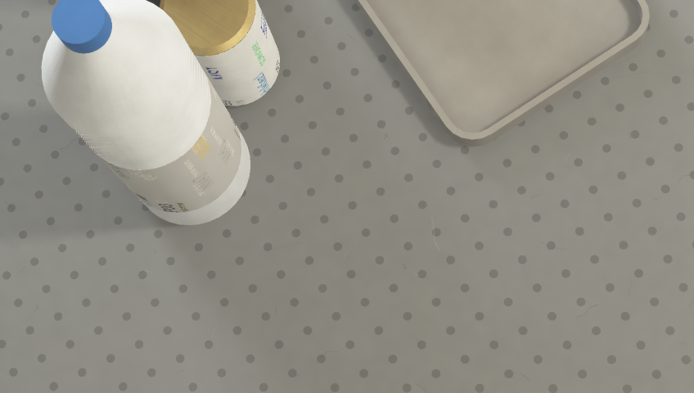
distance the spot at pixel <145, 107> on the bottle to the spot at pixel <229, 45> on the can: 150 millimetres
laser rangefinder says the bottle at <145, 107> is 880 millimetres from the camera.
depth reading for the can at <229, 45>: 1011 millimetres
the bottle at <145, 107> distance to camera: 880 millimetres
